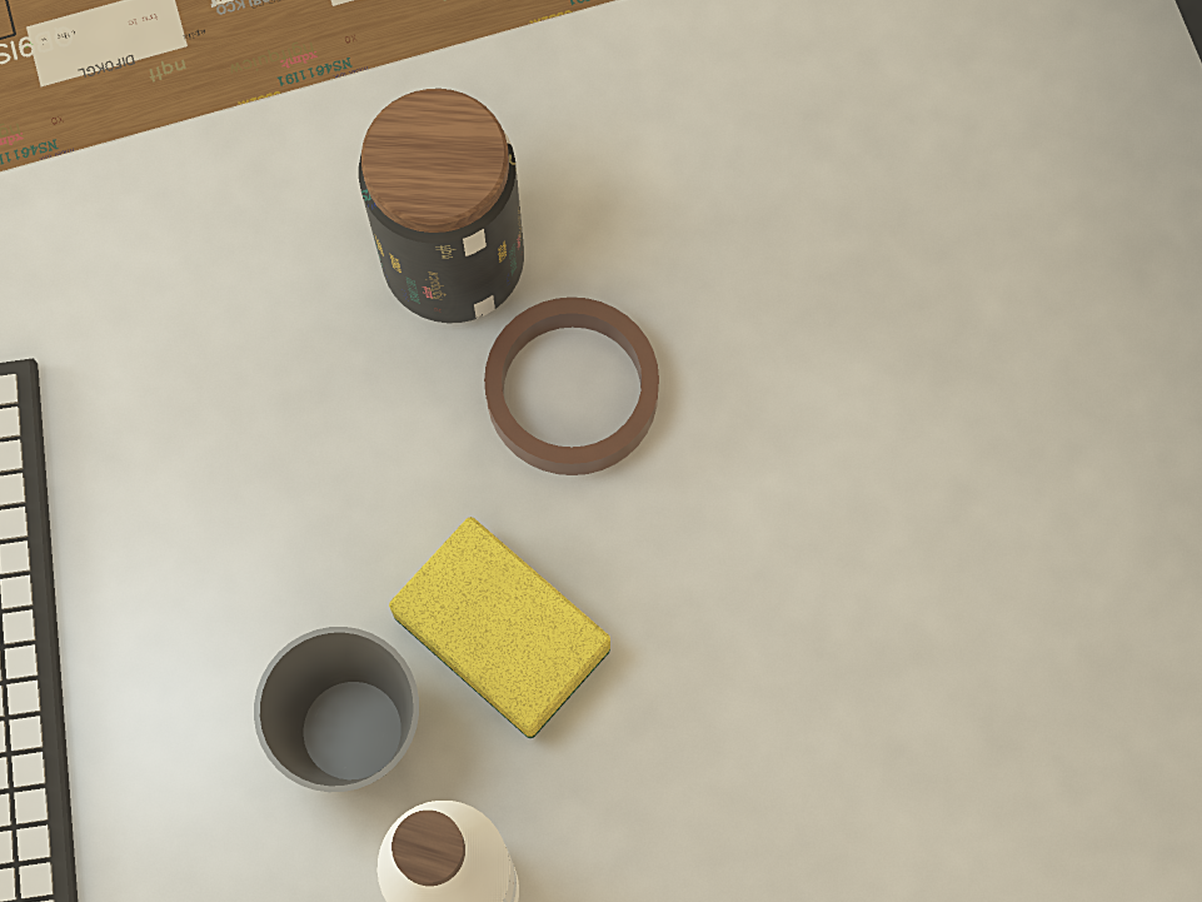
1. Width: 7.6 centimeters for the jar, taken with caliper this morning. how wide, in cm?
7.6 centimeters
